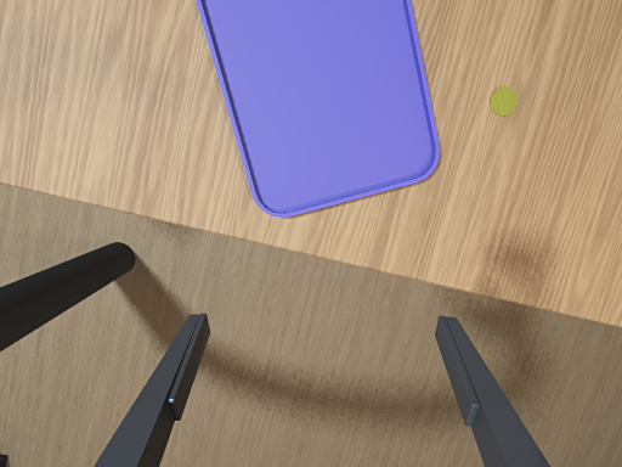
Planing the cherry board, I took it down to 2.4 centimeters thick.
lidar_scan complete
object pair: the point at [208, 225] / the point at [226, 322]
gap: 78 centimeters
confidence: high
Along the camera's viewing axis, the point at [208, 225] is 34.7 centimeters out.
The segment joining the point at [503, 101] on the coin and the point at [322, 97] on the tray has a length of 17 centimeters.
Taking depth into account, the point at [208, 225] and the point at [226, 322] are 78 centimeters apart.
